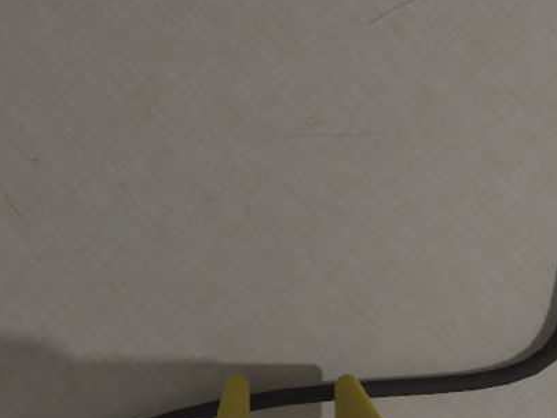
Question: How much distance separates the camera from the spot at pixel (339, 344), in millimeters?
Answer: 146 mm

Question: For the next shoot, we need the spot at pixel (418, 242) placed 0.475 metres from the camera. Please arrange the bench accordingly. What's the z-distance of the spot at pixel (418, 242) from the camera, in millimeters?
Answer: 149 mm

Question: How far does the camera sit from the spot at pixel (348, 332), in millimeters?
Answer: 147 mm

